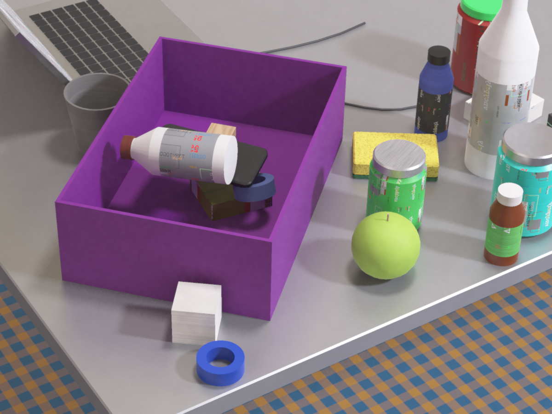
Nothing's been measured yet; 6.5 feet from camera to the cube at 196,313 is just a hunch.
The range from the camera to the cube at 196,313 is 5.4 feet.
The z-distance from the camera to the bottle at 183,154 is 5.8 feet.
